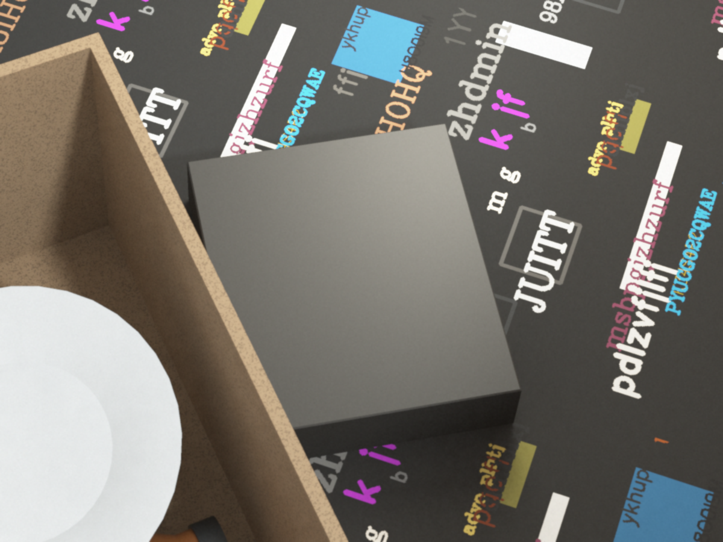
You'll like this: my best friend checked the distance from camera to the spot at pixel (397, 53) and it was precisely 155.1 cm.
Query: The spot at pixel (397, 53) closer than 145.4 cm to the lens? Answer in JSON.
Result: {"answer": false}
